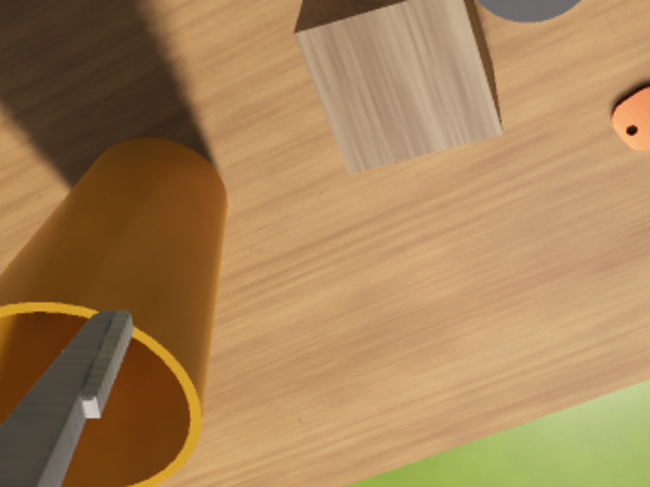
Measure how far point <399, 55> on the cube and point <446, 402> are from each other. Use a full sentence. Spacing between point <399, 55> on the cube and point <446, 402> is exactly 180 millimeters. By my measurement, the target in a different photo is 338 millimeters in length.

As the crow flies, point <399, 55> on the cube to point <446, 402> is 180 millimeters.

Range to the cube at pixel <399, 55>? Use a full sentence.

The cube at pixel <399, 55> is at a depth of 256 millimeters.

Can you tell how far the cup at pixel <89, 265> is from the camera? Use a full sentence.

The distance between the lens and the cup at pixel <89, 265> is 259 millimeters.

